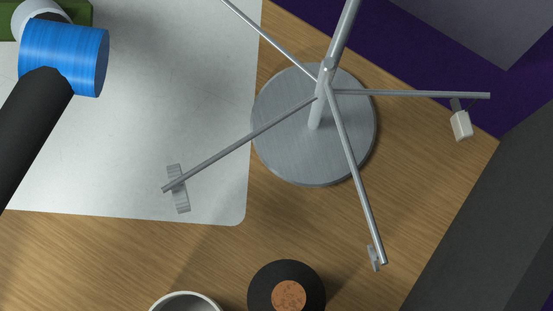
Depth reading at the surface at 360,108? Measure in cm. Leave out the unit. 132.3
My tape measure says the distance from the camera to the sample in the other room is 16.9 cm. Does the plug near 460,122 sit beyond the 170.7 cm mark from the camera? No.
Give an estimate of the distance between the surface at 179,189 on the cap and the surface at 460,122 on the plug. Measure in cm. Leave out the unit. 29.9
